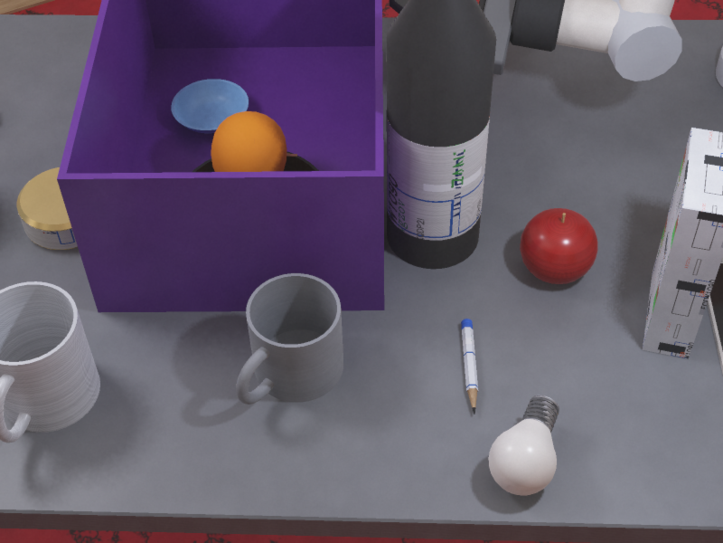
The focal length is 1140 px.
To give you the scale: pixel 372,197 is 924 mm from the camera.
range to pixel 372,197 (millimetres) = 924
